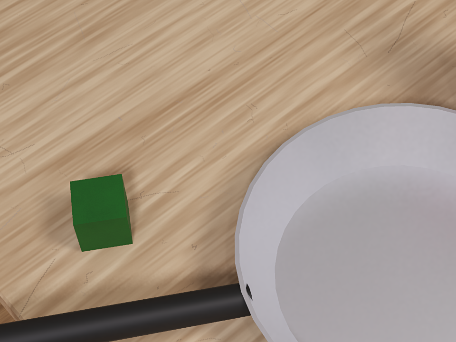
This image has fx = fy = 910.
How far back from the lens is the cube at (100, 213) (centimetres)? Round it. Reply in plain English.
Somewhere near 62 cm.
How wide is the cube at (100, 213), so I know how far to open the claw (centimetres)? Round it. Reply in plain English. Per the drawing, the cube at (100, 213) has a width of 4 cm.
It's 4 cm.
